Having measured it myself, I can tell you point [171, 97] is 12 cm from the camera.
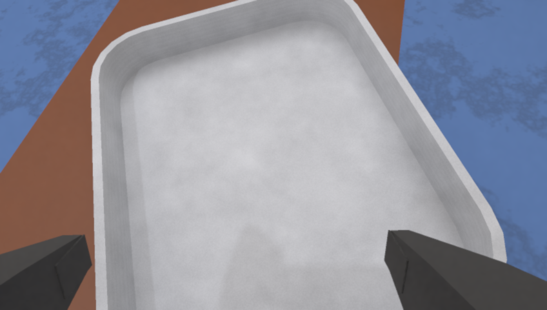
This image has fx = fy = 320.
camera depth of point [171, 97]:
12 cm
